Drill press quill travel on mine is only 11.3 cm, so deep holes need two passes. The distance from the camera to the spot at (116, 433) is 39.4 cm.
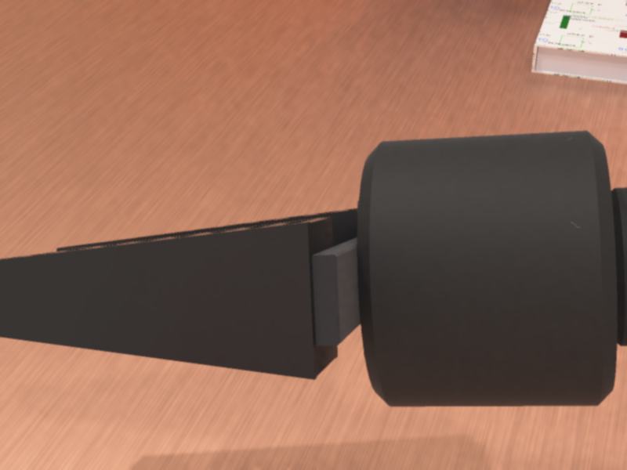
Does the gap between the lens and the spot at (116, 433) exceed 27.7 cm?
Yes

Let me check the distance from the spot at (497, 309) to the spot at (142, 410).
Straight line: 19 cm.

